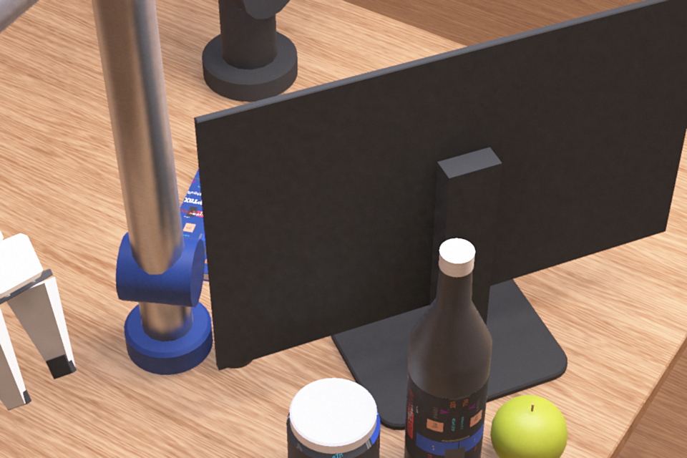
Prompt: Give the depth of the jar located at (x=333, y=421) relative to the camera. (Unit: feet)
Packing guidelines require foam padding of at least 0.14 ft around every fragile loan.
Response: Its depth is about 4.5 ft.

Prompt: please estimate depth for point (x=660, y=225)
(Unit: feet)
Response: It's 5.2 ft away.

